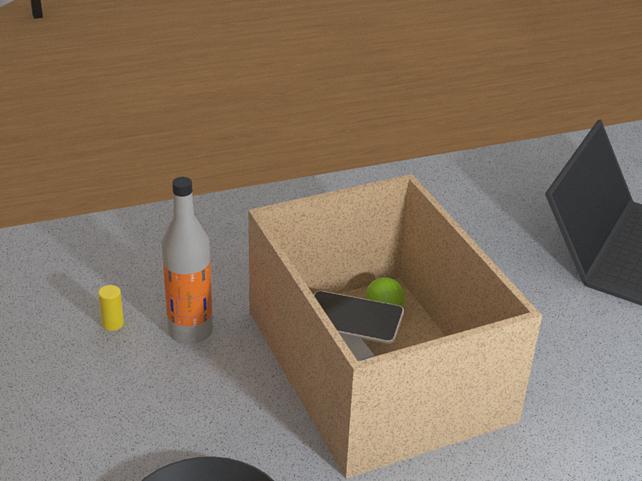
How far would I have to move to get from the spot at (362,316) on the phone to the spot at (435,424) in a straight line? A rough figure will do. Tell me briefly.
Roughly 0.3 m.
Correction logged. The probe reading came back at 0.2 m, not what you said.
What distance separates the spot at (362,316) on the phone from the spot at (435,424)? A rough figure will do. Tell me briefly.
According to the information above, 0.2 m.
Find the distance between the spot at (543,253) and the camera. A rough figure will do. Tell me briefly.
Depth: 1.5 m.
